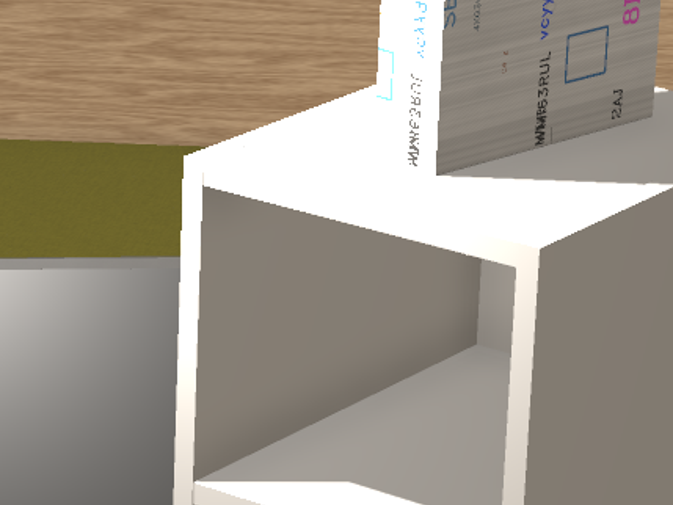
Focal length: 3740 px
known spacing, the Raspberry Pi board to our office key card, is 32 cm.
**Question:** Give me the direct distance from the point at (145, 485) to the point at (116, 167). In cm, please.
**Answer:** 320 cm

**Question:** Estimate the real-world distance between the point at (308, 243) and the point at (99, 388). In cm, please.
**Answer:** 42 cm

